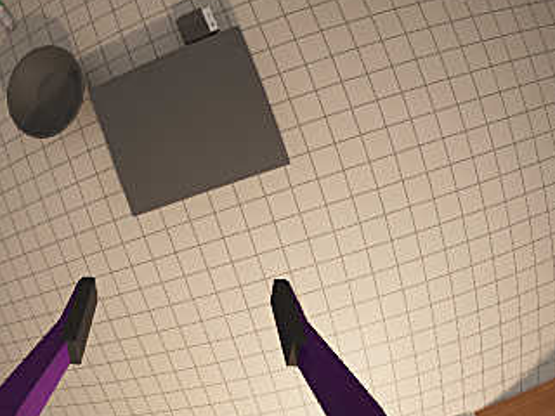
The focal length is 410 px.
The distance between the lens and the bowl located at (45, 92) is 0.428 m.
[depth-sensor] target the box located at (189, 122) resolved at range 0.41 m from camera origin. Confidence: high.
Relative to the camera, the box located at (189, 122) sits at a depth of 0.41 m.
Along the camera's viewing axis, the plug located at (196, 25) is 0.408 m out.
